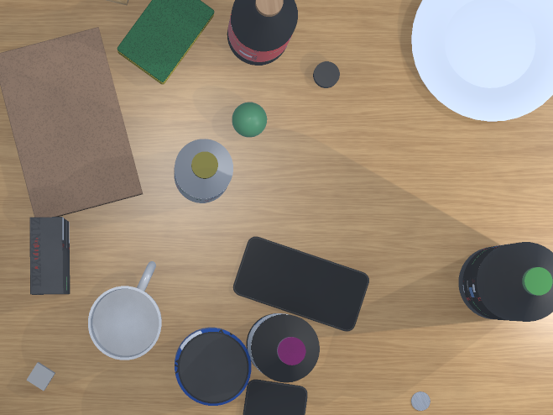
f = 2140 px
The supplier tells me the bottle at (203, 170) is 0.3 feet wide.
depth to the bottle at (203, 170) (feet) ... 10.9
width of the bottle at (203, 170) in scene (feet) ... 0.3
